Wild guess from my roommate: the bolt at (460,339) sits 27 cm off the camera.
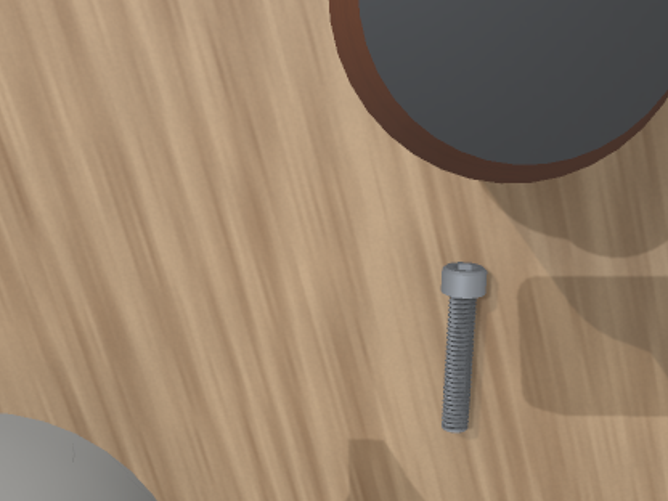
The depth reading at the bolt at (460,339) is 19.5 cm.
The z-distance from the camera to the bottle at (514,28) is 8.3 cm.
